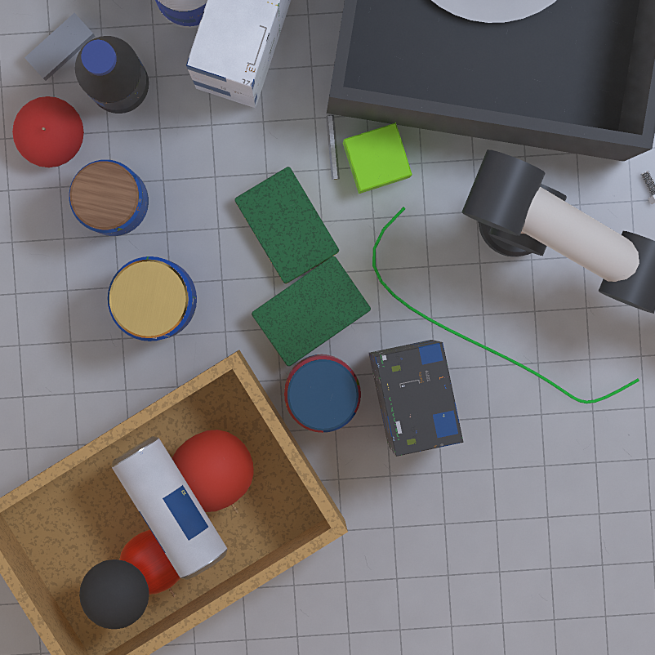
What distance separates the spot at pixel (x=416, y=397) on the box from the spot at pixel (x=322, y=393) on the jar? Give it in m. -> 0.1 m
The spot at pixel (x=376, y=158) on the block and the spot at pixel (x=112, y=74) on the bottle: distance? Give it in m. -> 0.29 m
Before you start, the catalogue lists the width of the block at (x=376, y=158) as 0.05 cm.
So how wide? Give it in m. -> 0.05 cm can't be right. It looks like about 0.05 m.
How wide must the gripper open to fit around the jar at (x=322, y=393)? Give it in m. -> 0.07 m
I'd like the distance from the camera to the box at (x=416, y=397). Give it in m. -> 2 m
